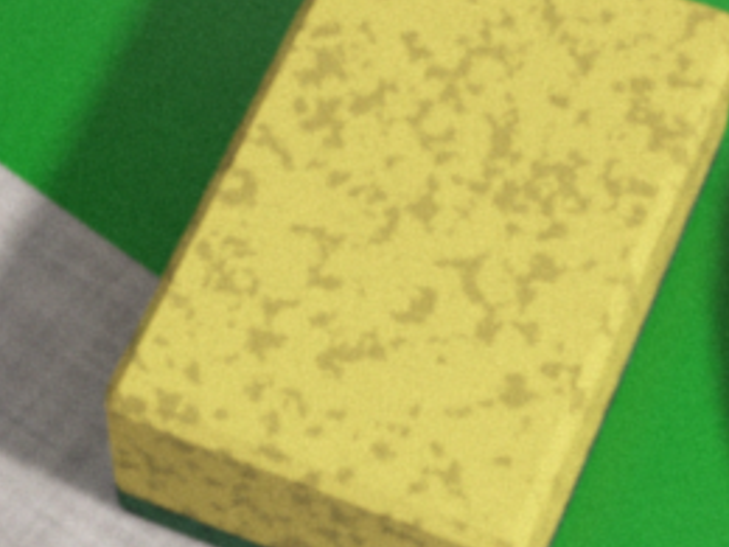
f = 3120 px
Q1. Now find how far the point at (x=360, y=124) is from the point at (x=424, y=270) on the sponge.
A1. I'd say 0.9 inches.

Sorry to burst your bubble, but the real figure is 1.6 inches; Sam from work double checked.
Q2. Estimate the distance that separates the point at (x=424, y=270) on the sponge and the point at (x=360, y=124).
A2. Straight line: 1.6 inches.

